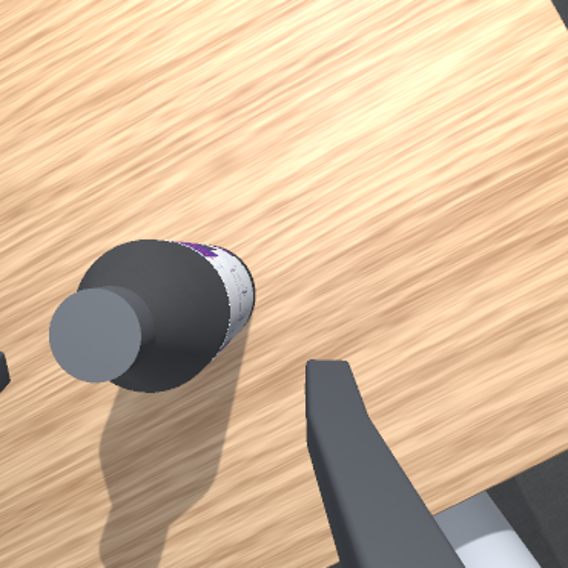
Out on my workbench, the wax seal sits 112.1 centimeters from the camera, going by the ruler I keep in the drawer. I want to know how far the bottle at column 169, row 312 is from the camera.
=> It's roughly 17.9 centimeters from the lens.
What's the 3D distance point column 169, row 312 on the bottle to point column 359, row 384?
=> Looks like 17.2 centimeters.
